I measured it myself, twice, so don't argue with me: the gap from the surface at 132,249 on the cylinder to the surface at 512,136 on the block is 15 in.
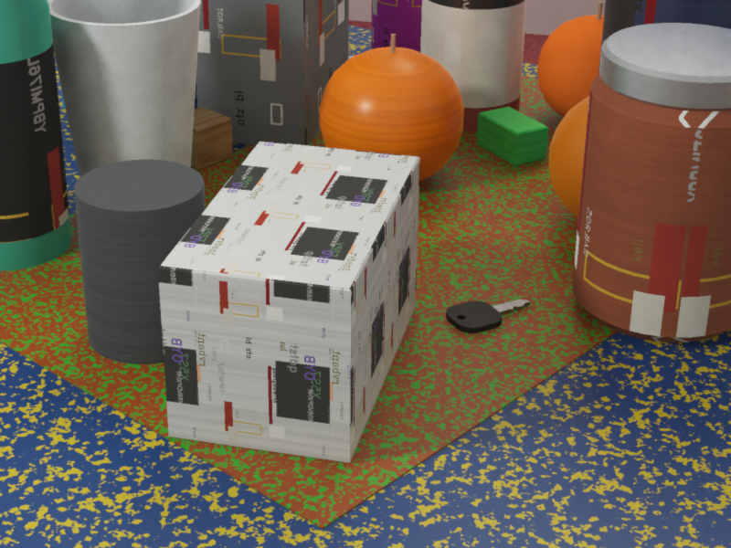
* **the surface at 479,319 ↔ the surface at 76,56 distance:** 12 in
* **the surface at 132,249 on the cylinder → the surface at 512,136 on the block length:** 15 in
